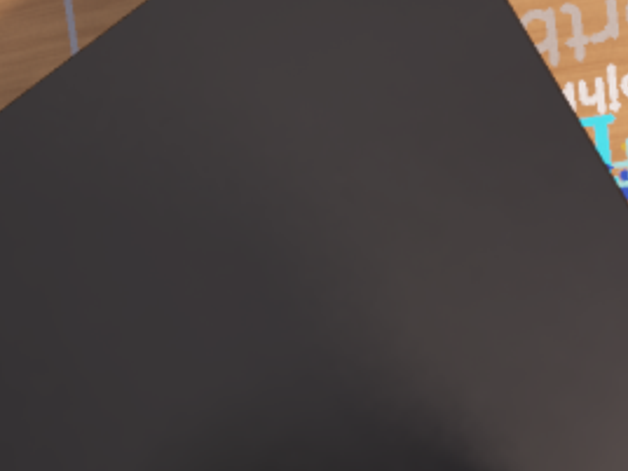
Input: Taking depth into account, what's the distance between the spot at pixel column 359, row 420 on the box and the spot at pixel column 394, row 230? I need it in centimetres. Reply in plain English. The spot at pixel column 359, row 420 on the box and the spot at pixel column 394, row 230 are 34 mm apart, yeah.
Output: Straight-line distance, the spot at pixel column 359, row 420 on the box to the spot at pixel column 394, row 230: 3.4 cm.
